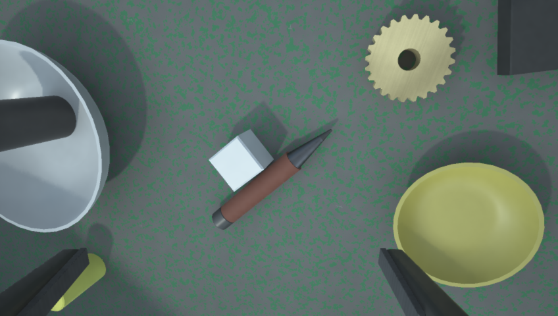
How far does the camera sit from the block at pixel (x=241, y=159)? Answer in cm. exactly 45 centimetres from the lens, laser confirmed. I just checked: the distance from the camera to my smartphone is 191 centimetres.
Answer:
45 centimetres
